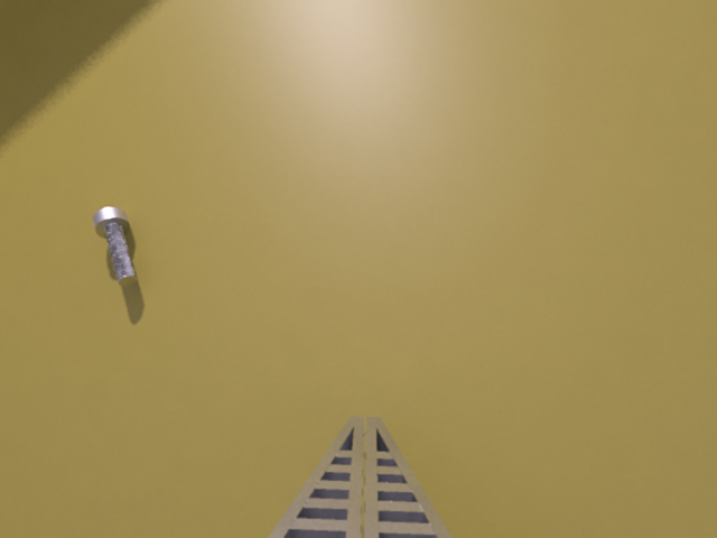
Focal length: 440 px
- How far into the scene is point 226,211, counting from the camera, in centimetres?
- roughly 21.1 cm
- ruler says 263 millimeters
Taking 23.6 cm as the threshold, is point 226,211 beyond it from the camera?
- yes
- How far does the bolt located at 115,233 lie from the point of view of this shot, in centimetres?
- roughly 26.2 cm
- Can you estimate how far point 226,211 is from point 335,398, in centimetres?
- roughly 13.1 cm
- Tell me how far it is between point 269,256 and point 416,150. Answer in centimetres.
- roughly 10 cm
